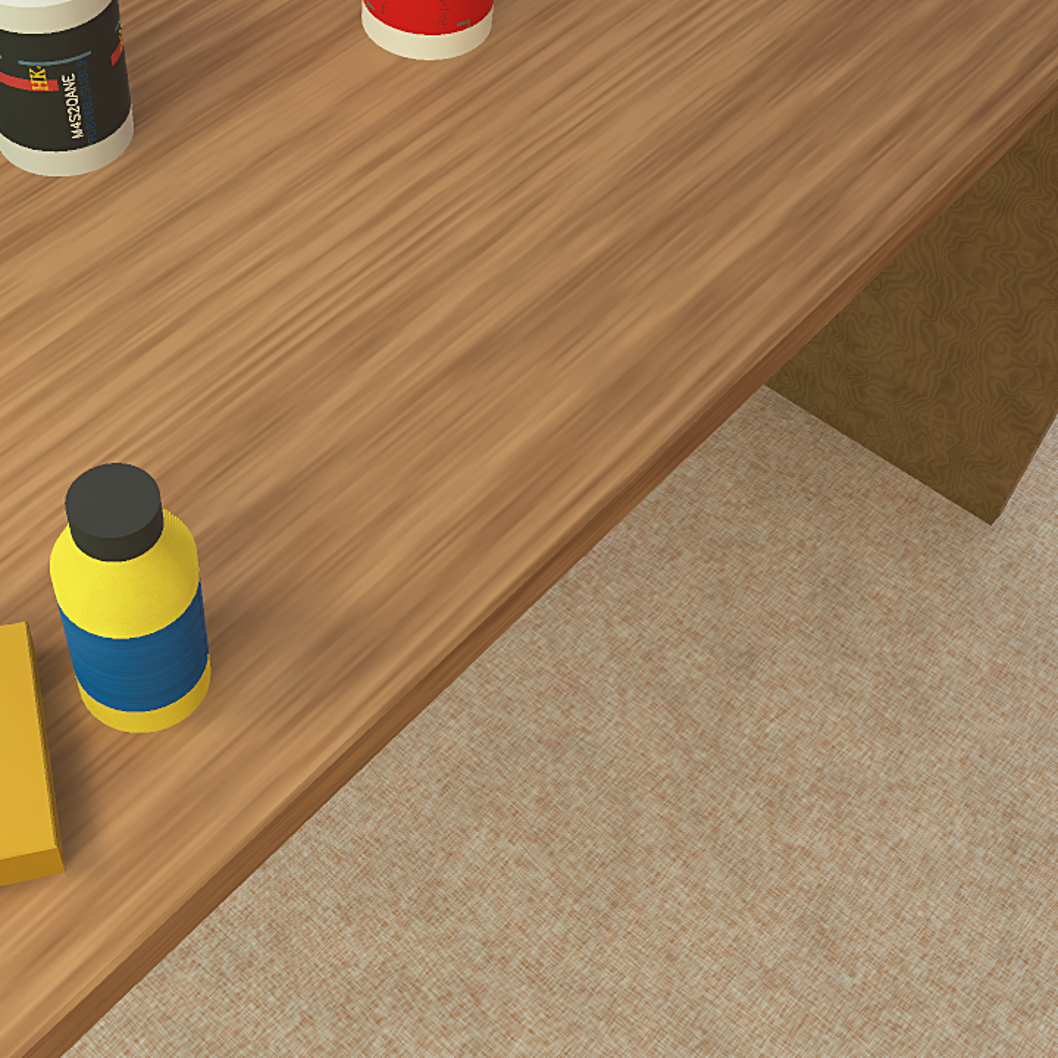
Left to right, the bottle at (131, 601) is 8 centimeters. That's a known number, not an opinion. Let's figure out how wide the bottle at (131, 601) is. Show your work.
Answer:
Real span ≈ 8.0 cm (your figure)
So the width is 8.0 cm.
